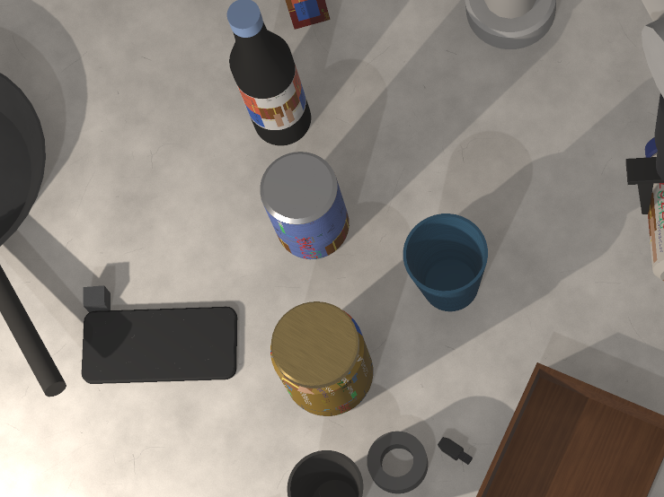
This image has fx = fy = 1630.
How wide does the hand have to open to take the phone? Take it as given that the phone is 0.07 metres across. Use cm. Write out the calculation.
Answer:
True span = 7.0 cm, as given
There's nothing to calculate: the width is 7.0 cm.
